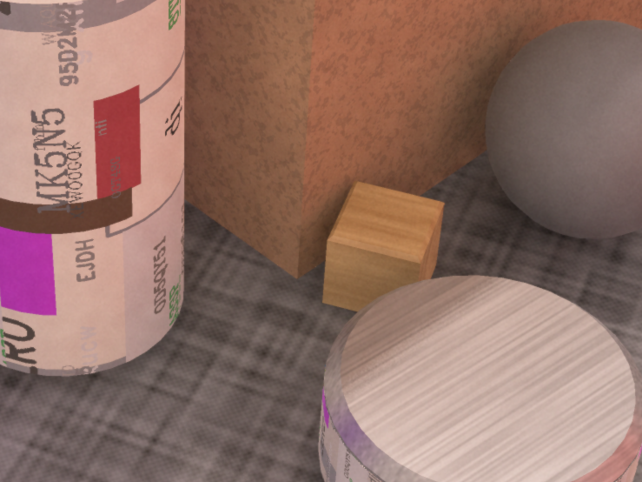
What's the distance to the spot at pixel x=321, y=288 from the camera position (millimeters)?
About 538 millimetres.
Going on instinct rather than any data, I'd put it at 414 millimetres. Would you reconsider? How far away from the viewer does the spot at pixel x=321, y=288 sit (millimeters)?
About 538 millimetres.
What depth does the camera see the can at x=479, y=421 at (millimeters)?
About 455 millimetres.
